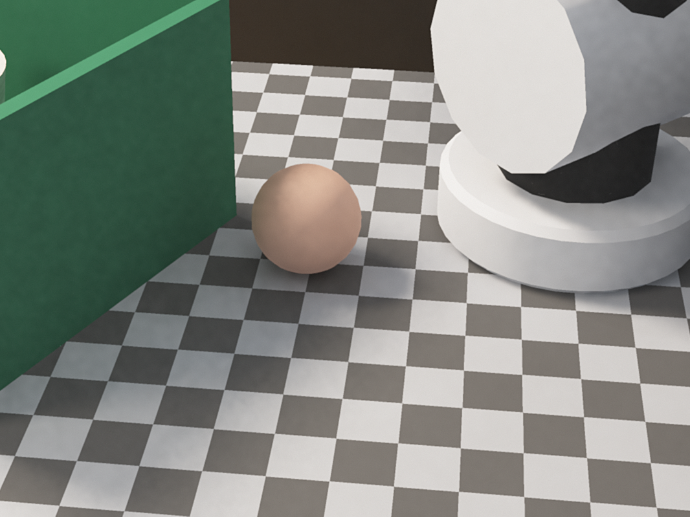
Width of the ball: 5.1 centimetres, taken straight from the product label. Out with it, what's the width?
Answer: 5.1 centimetres
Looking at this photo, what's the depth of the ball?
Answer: 61.5 centimetres
